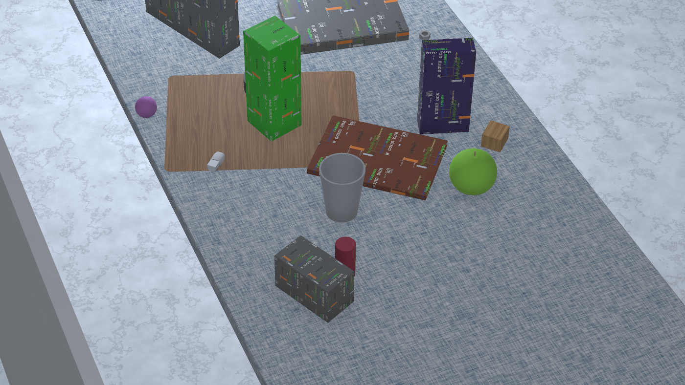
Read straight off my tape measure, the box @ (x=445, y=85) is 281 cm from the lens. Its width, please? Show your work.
Distance from the camera ≈ 281.0 cm (your figure)
Edges: (419, 84), (472, 87)
Span in the image = sqrt((472 - 419)^2 + (87 - 84)^2) = 53 px
Focal length ≈ 1510 px
Actual span = distance from the camera * span in the image / focal length = 281.0 * 53 / 1510 = 9.9 cm
